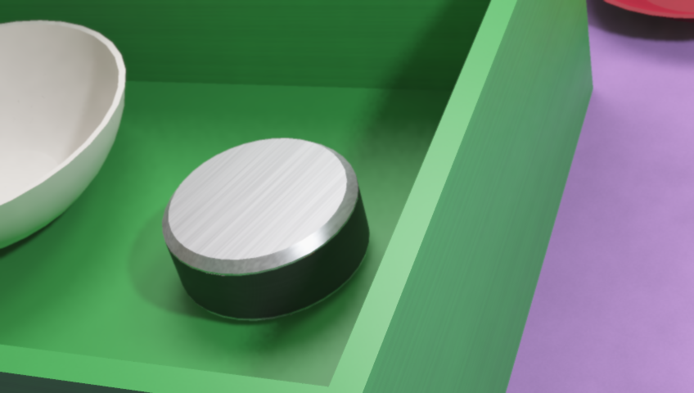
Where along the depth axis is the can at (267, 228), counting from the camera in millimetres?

Roughly 486 millimetres.

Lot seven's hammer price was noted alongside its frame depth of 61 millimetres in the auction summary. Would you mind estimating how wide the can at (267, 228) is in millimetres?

Roughly 82 millimetres.

